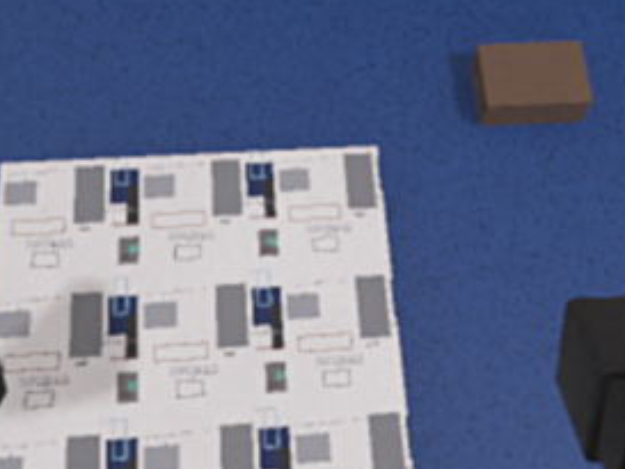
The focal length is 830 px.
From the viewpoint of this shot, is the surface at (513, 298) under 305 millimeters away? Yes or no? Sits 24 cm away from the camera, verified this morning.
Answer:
yes
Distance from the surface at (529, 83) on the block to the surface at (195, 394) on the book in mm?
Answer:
137 millimeters
